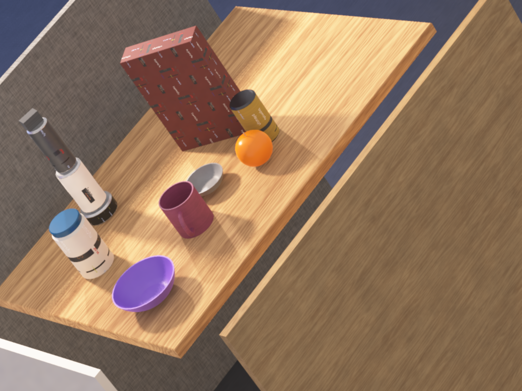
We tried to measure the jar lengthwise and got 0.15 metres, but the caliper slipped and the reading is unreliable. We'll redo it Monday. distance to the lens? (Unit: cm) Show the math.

True size ≈ 16.7 cm
Edge pixels: (58, 214), (104, 273)
Size in pixels = sqrt((104 - 58)^2 + (273 - 214)^2) = 75 px
Focal length ≈ 2030 px
Distance = focal length * true size / size in pixels = 2030 * 16.7 / 75 = 452.0 cm
